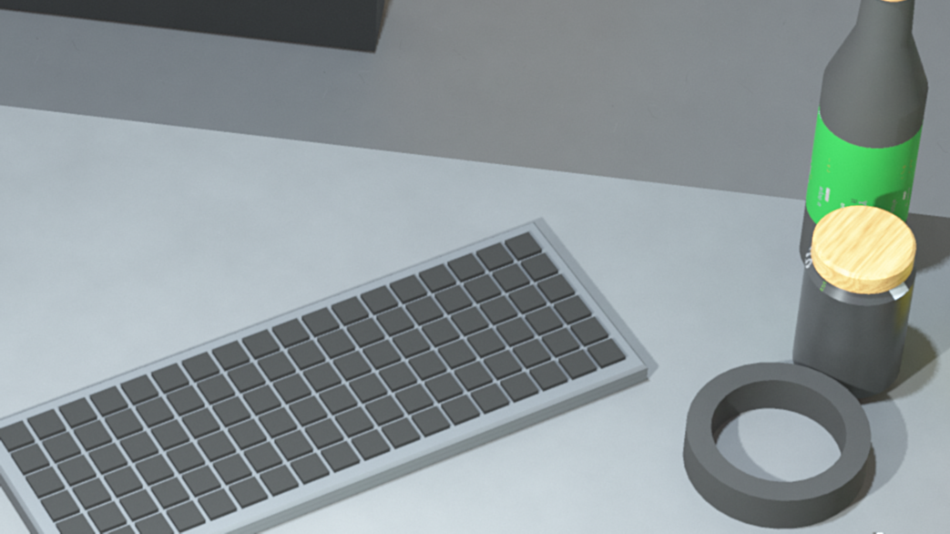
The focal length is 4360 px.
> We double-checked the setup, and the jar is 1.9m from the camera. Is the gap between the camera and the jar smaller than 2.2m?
Yes.
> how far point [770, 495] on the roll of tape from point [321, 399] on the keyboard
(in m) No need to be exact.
It comes to 0.2m.
